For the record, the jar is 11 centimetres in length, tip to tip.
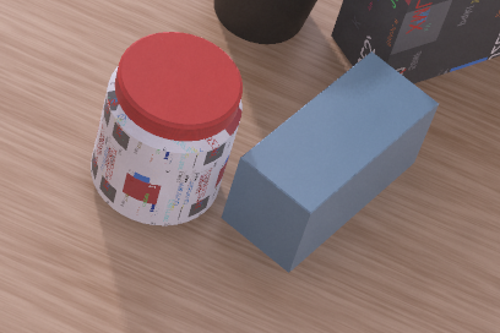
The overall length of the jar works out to 11 centimetres.
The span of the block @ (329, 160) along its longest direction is 13.5 centimetres.
